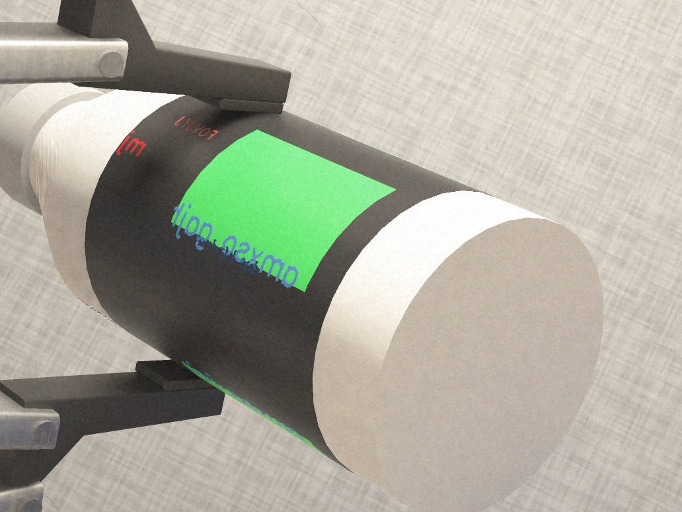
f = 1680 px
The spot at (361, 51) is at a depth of 56.3 cm.
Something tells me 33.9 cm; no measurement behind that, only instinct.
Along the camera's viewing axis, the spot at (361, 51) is 56.3 cm out.
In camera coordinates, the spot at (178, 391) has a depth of 31.9 cm.
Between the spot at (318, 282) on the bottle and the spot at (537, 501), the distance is 27.2 cm.
